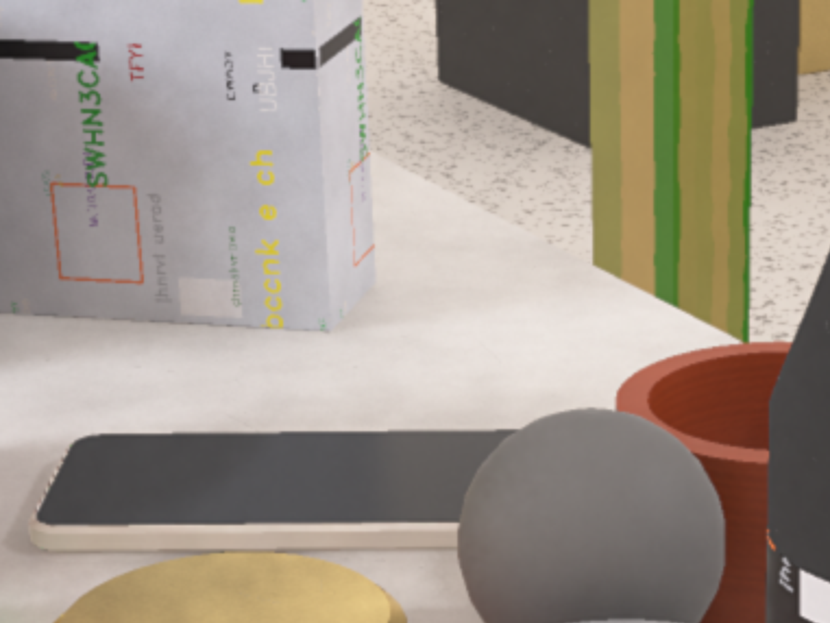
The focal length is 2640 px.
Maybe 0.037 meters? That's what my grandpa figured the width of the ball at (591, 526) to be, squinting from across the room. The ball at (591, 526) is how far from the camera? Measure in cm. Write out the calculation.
True size ≈ 6.4 cm
Edge pixels: (458, 531), (721, 510)
Size in pixels = √((721 − 458)² + (531 − 510)²) = 264 px
Depth = focal length × true size / size in pixels = 2640 × 6.4 / 264 = 64.0 cm
